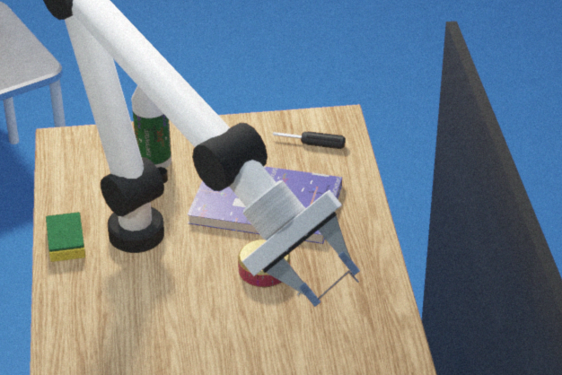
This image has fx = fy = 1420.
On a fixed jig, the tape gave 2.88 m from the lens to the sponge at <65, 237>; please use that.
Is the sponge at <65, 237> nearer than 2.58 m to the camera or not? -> no
